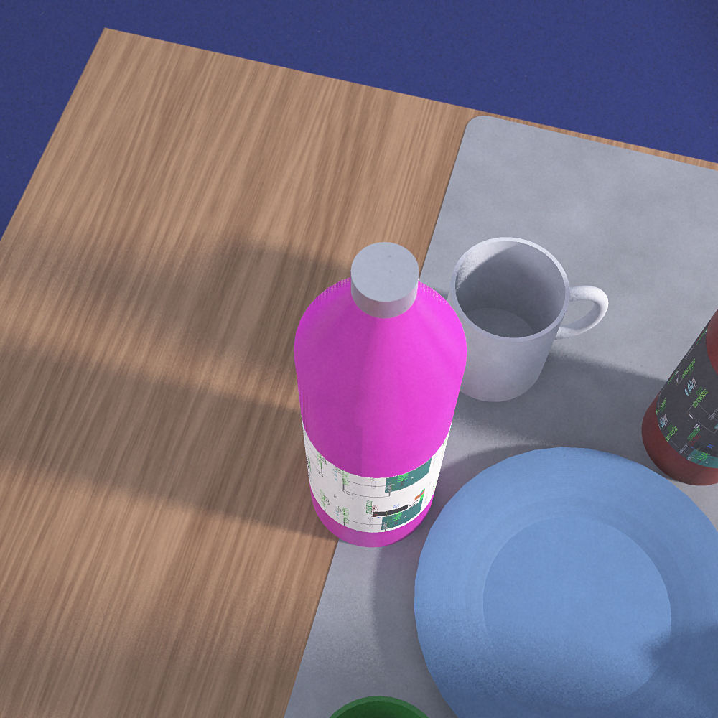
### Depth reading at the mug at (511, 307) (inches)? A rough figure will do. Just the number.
31

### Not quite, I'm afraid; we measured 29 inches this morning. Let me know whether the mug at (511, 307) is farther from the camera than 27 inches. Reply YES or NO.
YES.

